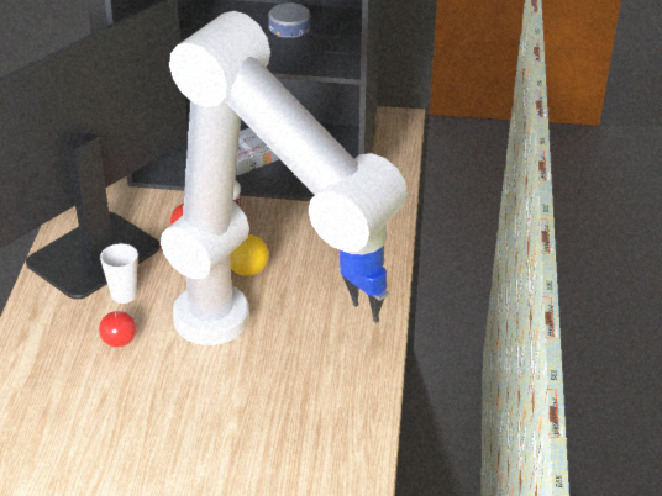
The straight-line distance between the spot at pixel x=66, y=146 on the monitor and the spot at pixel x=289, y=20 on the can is 1.7 feet.
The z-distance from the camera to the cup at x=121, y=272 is 7.4 feet.
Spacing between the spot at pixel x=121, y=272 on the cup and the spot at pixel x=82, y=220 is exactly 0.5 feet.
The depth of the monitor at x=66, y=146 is 7.8 feet.
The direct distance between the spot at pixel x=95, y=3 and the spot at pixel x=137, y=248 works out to 2.2 feet.
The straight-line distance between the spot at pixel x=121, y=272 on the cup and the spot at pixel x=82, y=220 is 0.5 feet.
